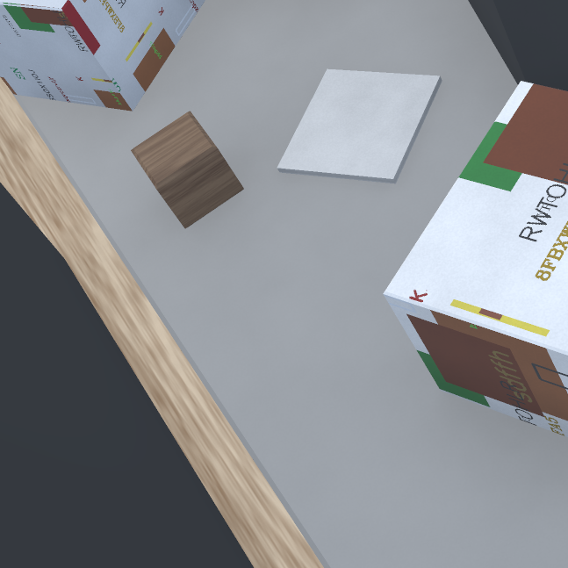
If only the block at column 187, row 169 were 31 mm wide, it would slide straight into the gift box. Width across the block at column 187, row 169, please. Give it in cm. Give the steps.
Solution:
Distance ≈ 61.6 cm
Endpoints: (157, 189), (217, 149)
Span in pixels = √((217 − 157)² + (189 − 149)²) = 72 px
Focal length ≈ 1510 px
Physical span = distance × span in pixels ÷ focal length = 61.6 × 72 ÷ 1510 = 2.9 cm
